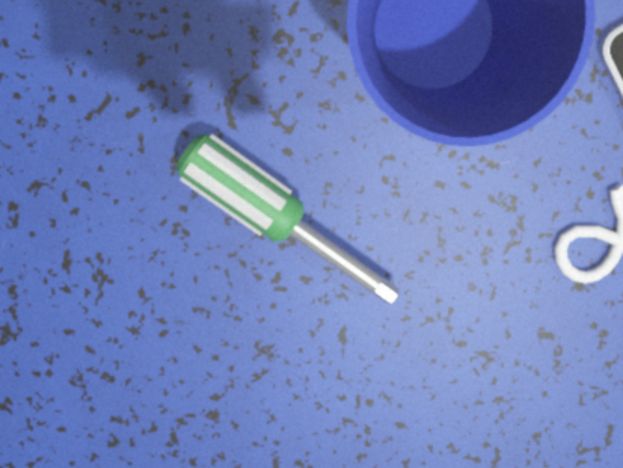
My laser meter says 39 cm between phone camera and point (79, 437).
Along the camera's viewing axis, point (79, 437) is 39 cm out.
